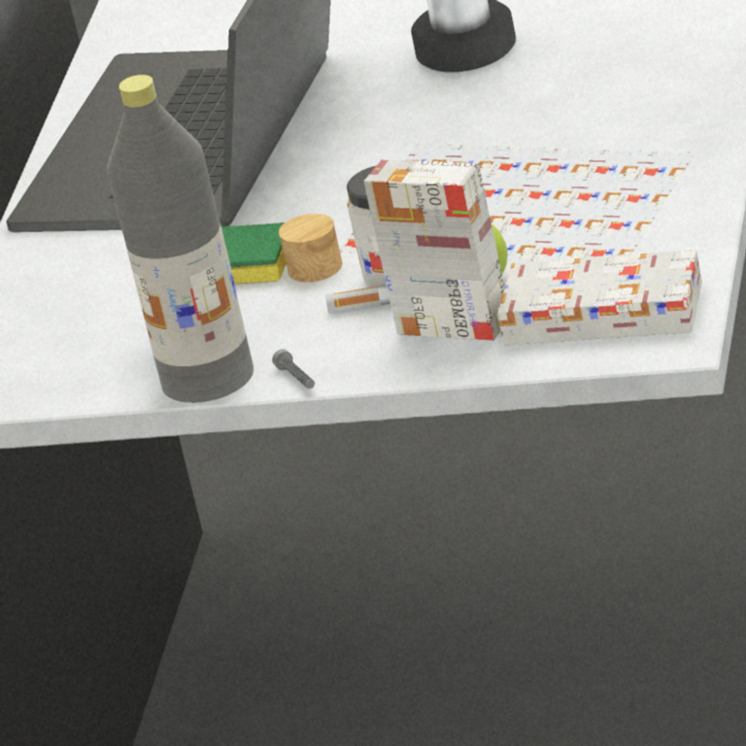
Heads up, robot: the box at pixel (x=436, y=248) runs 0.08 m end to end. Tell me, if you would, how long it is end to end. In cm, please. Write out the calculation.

Real size = 8.0 cm (your figure)
There's nothing to calculate: the length is 8.0 cm.
